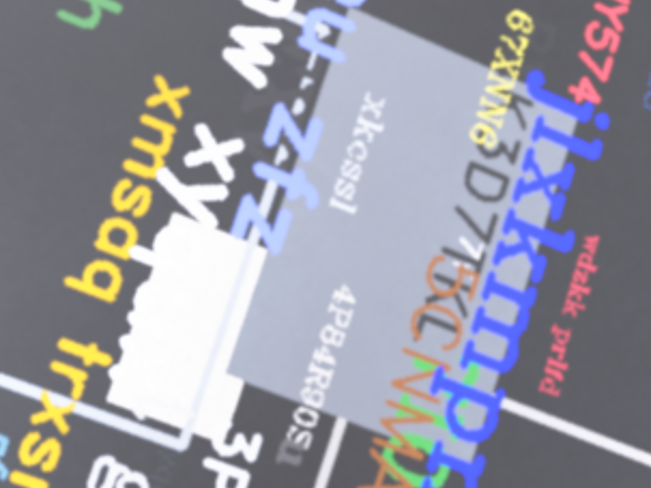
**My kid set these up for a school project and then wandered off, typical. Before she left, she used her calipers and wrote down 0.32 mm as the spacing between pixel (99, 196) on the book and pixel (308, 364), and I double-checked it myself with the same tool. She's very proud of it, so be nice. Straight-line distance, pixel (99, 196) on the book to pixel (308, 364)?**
About 48 mm, going by the photo. Is 0.32 mm a typo?

